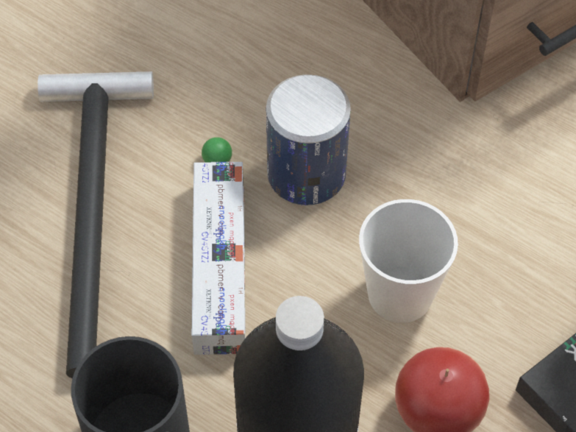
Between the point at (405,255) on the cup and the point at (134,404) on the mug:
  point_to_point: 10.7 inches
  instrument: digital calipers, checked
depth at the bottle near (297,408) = 34.6 inches.
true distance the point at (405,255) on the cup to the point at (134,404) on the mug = 10.7 inches.
